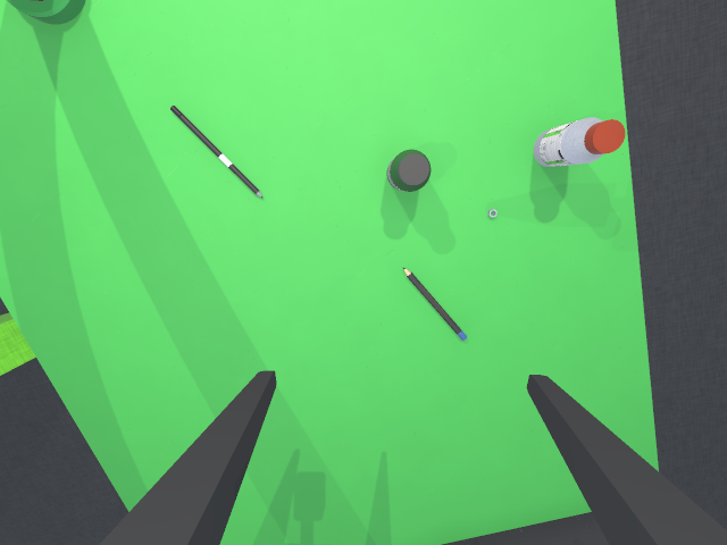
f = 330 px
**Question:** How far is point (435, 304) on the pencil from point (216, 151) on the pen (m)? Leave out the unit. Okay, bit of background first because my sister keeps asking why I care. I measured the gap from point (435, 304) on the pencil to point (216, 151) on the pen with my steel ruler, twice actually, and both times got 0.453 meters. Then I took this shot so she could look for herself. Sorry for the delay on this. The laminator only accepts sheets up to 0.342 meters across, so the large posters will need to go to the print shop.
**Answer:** 0.453

